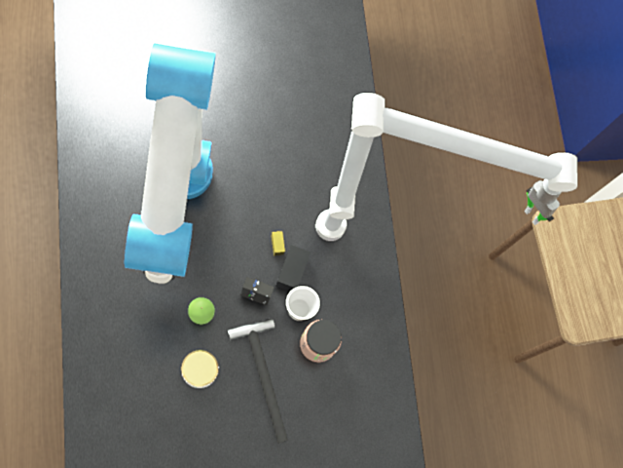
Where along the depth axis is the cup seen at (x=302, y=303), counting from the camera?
2.17 m
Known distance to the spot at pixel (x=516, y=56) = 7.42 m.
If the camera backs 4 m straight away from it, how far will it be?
11.42 m
